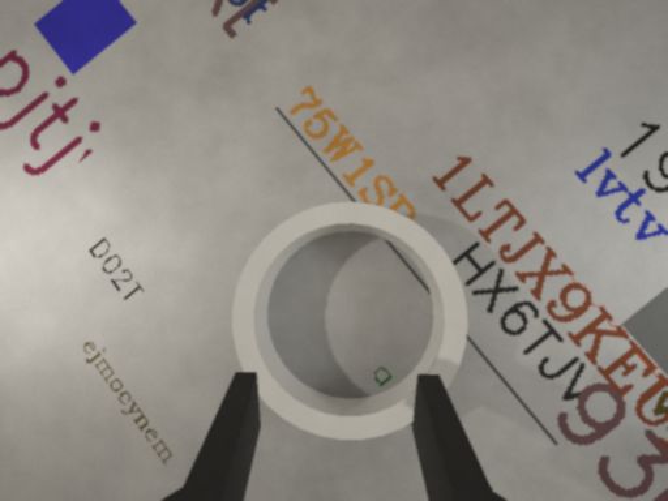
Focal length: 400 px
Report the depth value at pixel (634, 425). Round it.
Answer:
17 centimetres.
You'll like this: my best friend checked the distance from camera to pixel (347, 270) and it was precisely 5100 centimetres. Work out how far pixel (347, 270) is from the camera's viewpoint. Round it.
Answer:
Roughly 18 centimetres. The 5100 centimetres figure must have the wrong number or unit.
